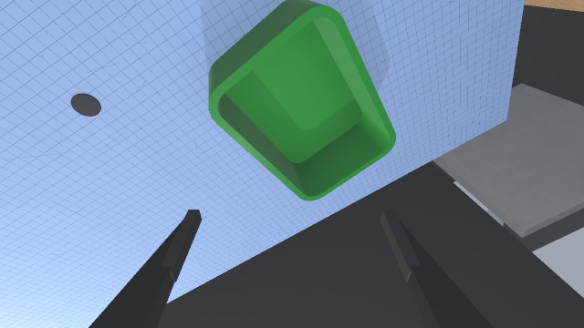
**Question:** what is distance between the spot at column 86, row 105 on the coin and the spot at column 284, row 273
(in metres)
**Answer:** It comes to 0.628 m.

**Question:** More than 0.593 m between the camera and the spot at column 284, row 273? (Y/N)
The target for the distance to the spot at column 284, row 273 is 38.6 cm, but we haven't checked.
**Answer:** Y

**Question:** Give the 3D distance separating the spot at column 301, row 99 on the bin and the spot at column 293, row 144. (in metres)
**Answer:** I get 0.053 m.

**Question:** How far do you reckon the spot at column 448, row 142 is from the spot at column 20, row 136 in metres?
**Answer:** Estimated: 0.471 m.

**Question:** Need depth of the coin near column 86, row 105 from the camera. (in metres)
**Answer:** I'd say 0.206 m.

